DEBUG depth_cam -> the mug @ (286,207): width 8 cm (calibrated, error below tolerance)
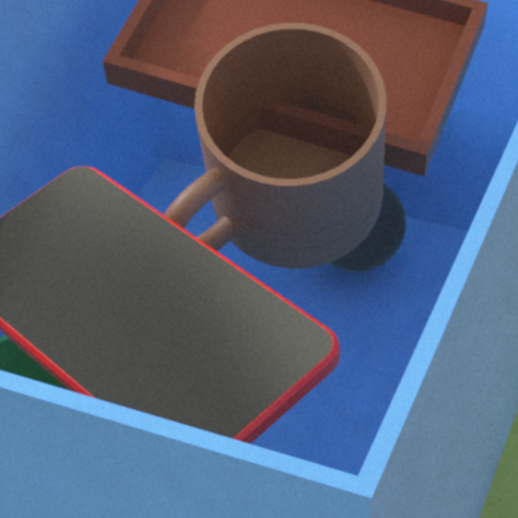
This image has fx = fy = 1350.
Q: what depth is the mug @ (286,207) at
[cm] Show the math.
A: Actual span ≈ 8.0 cm (as stated)
Endpoints: (195, 119), (382, 168)
Span in pixels = √((382 - 195)² + (168 - 119)²) = 193 px
Depth = focal length · actual span / span in pixels = 1350 · 8.0 / 193 = 56.0 cm
